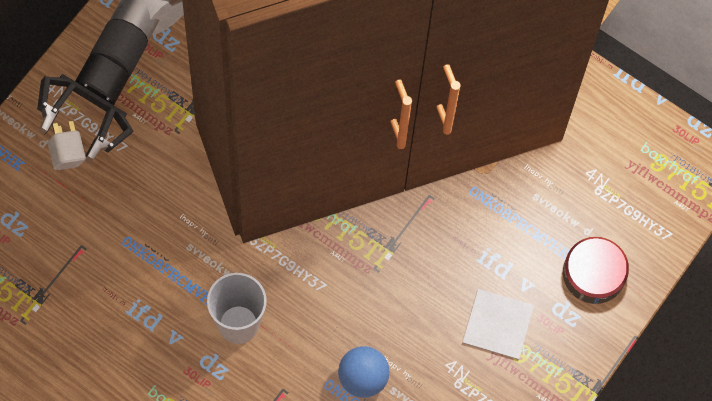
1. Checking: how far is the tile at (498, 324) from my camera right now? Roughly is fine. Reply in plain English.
That's 2.8 meters.
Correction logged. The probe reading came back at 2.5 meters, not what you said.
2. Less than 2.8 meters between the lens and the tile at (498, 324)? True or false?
True
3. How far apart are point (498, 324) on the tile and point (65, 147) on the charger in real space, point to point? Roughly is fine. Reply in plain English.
0.5 meters
